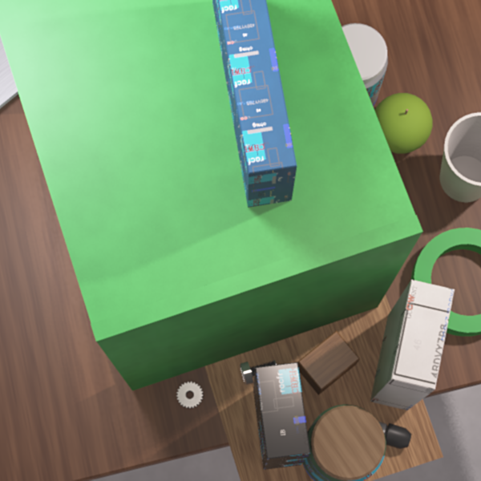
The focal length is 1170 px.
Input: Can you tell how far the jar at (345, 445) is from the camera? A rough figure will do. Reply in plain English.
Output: About 1.05 m from the camera.
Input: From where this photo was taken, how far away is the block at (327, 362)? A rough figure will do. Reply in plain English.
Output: Looks like 1.16 m.
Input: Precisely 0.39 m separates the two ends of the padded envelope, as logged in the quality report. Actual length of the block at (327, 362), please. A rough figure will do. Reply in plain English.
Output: 0.05 m or so.
